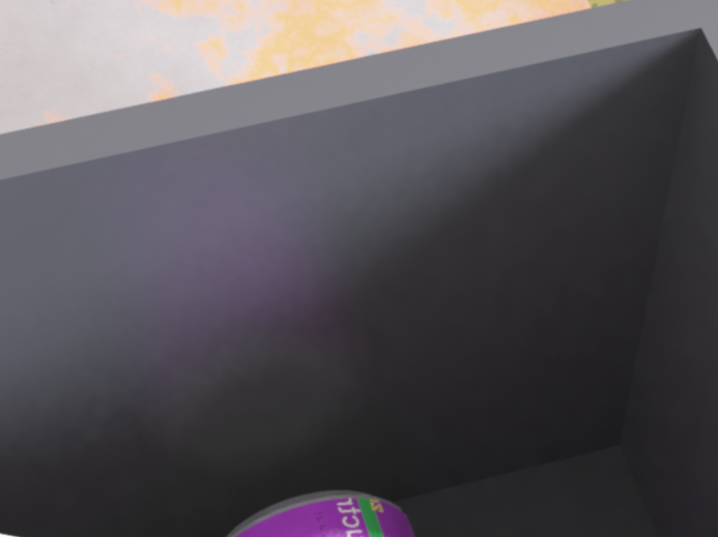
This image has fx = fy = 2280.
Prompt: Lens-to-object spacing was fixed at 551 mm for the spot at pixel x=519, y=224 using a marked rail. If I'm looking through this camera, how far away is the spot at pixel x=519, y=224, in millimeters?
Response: 551

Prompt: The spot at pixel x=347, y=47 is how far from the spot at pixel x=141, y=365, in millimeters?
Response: 222

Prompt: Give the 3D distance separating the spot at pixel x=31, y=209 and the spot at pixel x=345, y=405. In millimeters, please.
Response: 130

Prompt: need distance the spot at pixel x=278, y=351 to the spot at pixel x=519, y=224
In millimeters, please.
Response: 68

